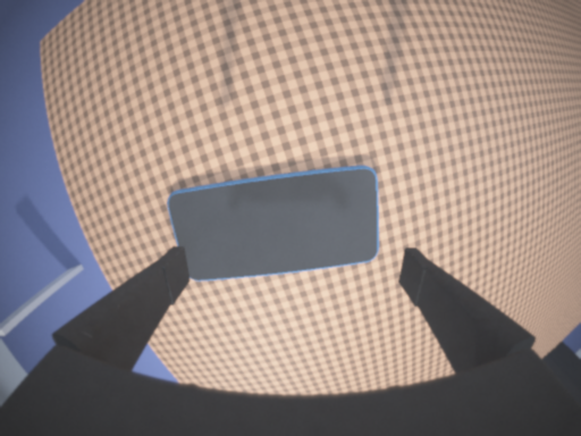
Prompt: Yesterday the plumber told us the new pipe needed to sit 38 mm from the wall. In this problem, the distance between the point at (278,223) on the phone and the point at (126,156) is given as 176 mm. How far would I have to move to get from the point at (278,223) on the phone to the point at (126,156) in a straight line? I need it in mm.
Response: 176 mm

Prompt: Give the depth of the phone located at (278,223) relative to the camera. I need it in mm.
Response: 236 mm

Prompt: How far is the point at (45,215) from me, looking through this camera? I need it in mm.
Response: 1431 mm

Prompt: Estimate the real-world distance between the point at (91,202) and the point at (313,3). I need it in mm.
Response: 324 mm

